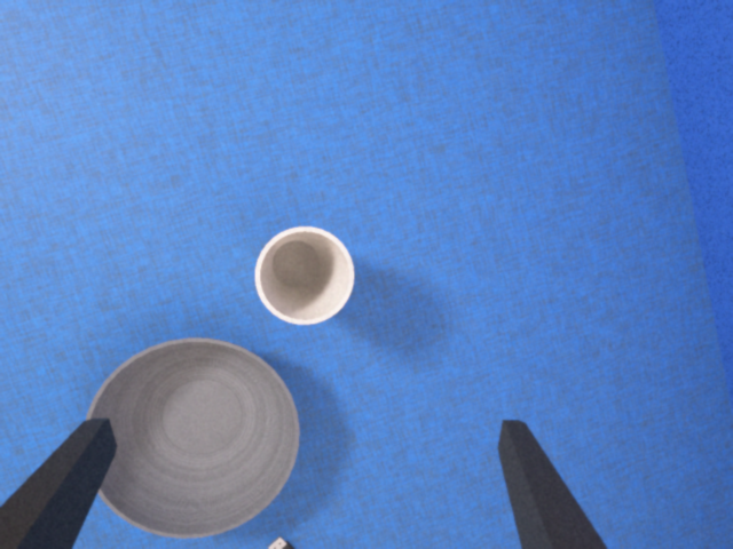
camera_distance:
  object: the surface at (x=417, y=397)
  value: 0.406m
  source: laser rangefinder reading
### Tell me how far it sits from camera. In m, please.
0.406m

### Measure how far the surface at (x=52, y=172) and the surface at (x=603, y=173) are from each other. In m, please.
0.396m

